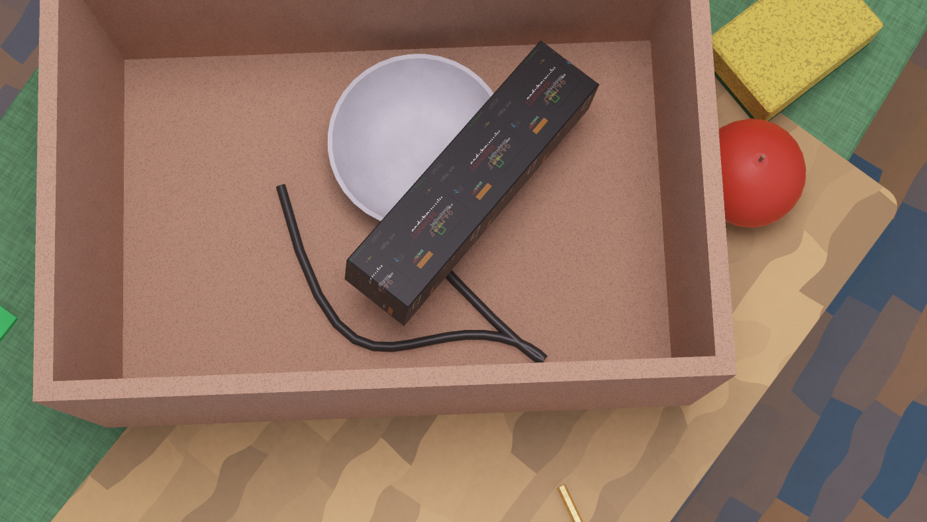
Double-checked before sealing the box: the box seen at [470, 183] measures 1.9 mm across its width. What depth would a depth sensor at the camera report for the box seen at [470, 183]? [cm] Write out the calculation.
1.9 mm can't be right, so I'll go by the picture.
True size ≈ 5.2 cm
Opposite edges: (439, 154), (503, 209)
Size in the image = √((503 - 439)² + (209 - 154)²) = 84 px
Focal length ≈ 1490 px
Distance = focal length × true size / size in the image = 1490 × 5.2 / 84 = 92.2 cm
